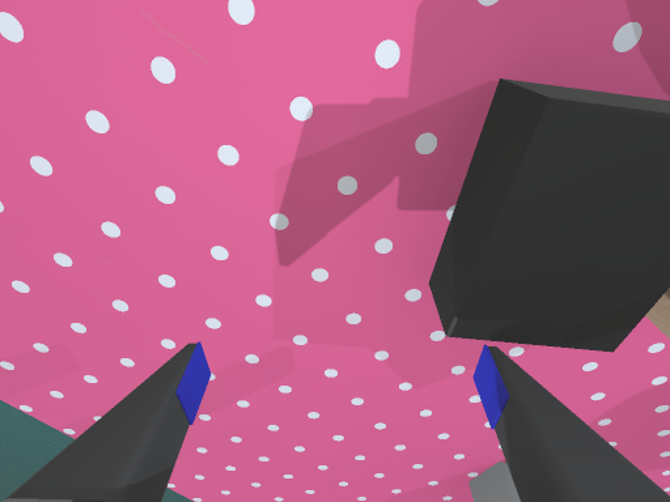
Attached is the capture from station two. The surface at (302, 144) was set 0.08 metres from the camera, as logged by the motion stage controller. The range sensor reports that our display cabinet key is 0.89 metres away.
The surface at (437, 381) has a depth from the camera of 0.13 metres.
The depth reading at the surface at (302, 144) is 0.08 metres.
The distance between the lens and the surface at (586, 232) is 0.07 metres.
